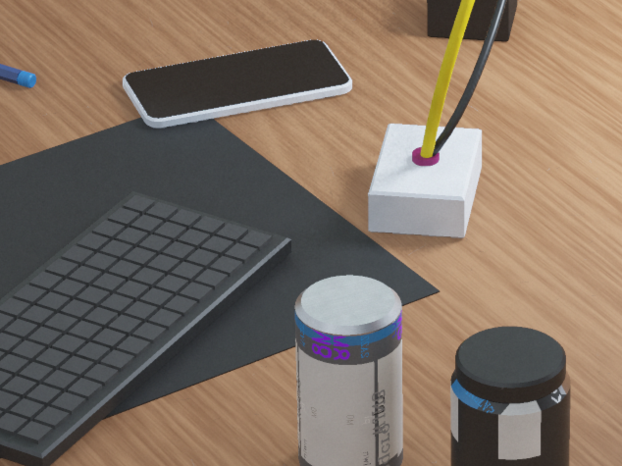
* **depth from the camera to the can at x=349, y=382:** 2.53 meters
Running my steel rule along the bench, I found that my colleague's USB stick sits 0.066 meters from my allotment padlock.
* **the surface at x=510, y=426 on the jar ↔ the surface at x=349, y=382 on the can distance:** 0.11 meters
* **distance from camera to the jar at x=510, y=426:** 2.49 meters
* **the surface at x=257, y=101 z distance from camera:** 2.98 meters
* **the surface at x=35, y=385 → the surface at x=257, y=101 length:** 0.4 meters
